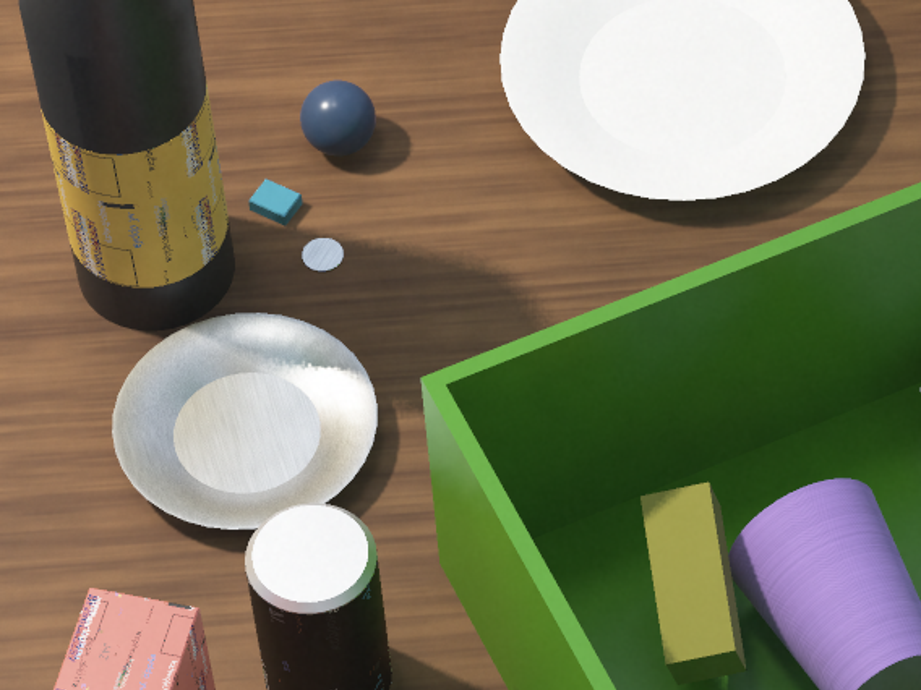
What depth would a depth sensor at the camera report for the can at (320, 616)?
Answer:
Roughly 2.05 meters.
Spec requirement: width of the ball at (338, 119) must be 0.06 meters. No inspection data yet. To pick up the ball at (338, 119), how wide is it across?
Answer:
I'd estimate 0.04 meters.
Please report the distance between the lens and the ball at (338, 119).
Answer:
Estimated at 2.31 meters.
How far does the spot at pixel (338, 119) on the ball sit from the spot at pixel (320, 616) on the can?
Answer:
Looks like 0.39 meters.
